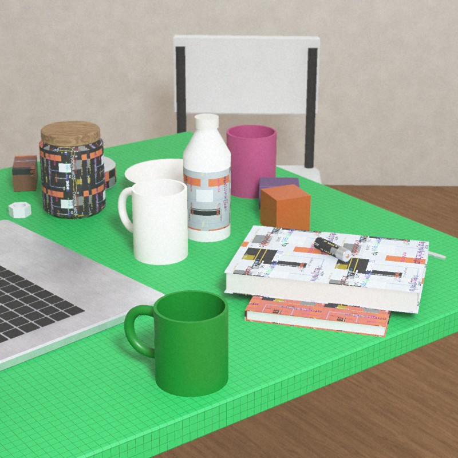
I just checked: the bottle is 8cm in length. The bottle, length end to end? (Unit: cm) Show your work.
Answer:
Actual span: about 8.0 cm (from the question)
There's nothing to calculate: the length is 8.0 cm.
